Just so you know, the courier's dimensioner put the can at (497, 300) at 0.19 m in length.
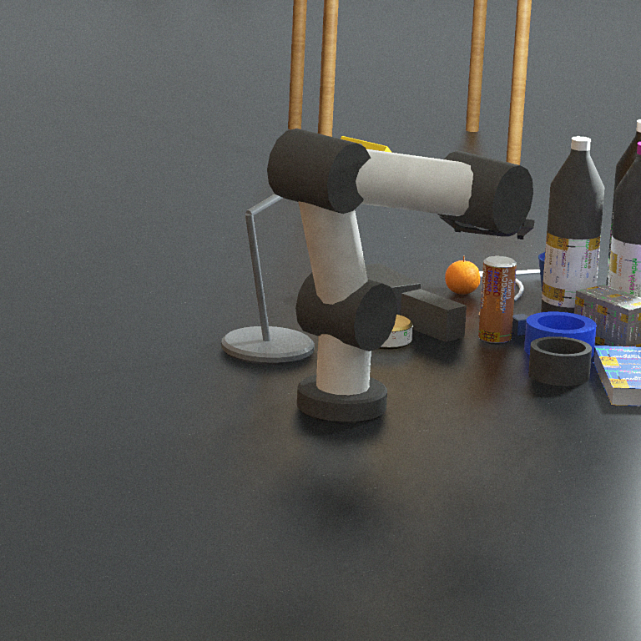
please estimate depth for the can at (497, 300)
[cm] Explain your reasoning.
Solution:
Physical size ~ 19.0 cm, as given
Edge pixels: (494, 344), (500, 256)
Size in the image = sqrt((500 - 494)**2 + (344 - 256)**2) = 88 px
Focal length ~ 2640 px
Distance from the camera = focal length * physical size / size in the image = 2640 * 19.0 / 88 = 570.0 cm
